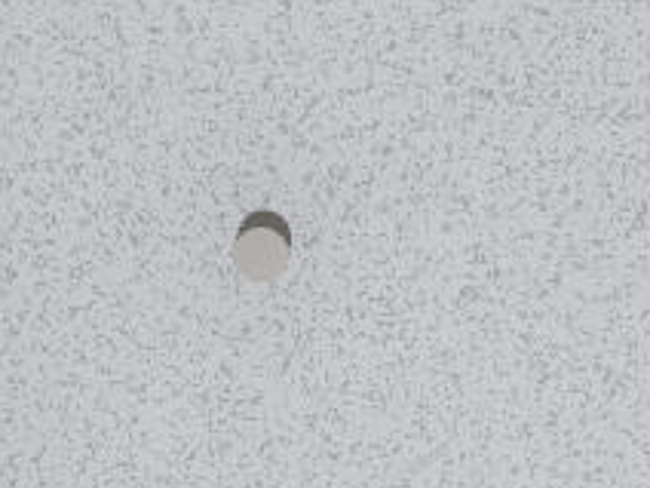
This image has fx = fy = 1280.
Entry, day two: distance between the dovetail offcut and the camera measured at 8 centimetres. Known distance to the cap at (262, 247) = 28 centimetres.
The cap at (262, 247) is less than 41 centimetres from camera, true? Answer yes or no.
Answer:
Yes
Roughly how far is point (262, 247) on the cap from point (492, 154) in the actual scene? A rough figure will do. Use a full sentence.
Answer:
A straight line from point (262, 247) on the cap to point (492, 154) would be 6 centimetres long.
